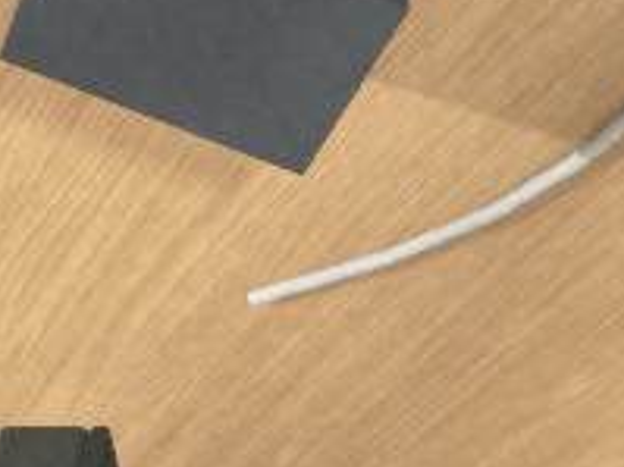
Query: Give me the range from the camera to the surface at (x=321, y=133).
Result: About 33 cm.
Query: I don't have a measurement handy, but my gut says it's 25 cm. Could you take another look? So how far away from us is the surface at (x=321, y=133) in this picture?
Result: Maybe 33 cm.
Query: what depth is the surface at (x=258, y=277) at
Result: Looks like 45.5 cm.
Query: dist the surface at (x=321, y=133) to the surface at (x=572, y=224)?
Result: ~13.6 cm
